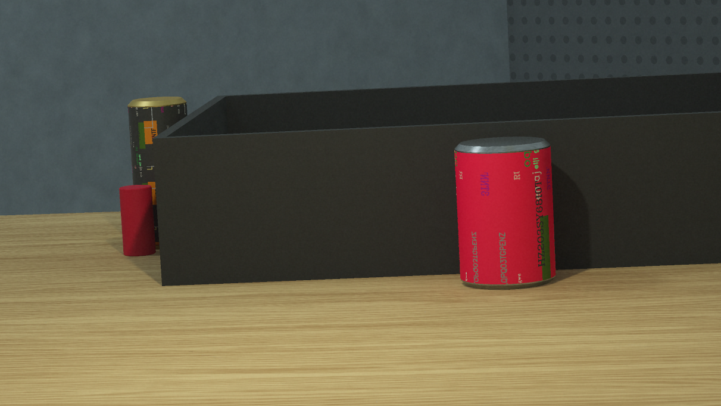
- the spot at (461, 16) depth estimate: 6.22 metres.
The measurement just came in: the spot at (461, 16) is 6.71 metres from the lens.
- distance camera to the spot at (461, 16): 6.71 metres.
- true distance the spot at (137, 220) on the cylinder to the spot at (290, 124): 0.28 metres.
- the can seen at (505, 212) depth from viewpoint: 1.74 metres.
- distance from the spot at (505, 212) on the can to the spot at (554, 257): 0.07 metres.
